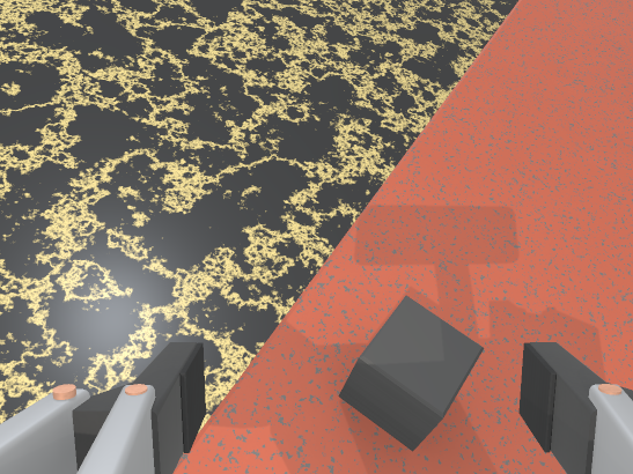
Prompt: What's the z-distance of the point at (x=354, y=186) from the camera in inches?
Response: 59.8

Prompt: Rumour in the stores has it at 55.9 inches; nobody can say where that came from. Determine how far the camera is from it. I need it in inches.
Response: 59.8

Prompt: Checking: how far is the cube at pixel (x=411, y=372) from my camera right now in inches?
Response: 8.1

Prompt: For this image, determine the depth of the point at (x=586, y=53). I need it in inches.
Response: 17.2

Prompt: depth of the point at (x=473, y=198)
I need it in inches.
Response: 12.5

